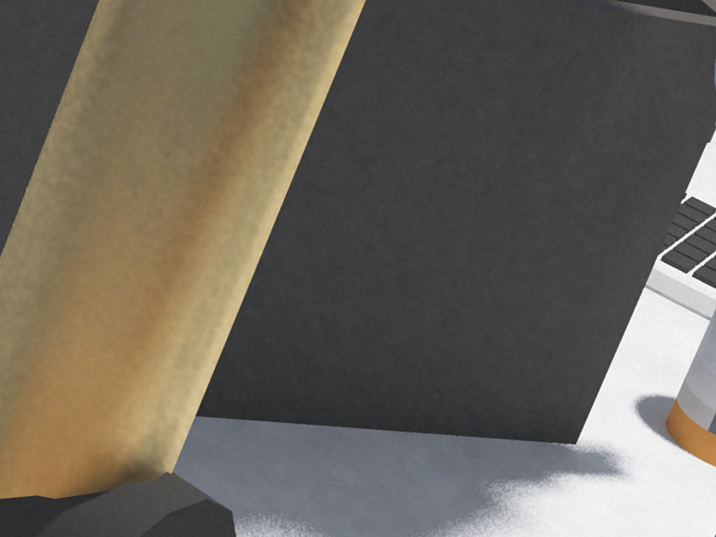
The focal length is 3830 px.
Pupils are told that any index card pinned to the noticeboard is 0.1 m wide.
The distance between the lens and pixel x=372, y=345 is 1.71 m.
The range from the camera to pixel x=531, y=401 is 1.78 m.
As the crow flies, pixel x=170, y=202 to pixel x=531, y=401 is 0.58 m.
